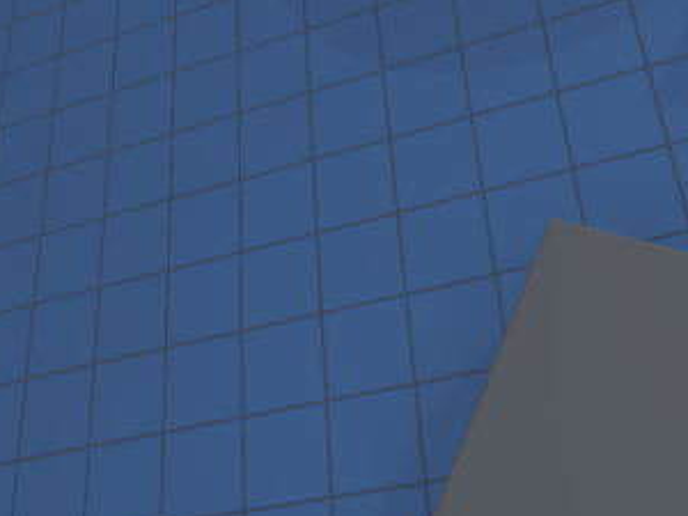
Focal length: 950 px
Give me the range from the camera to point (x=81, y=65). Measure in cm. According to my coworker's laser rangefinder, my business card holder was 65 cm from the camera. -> About 35.2 cm
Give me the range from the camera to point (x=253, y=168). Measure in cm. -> About 30.1 cm
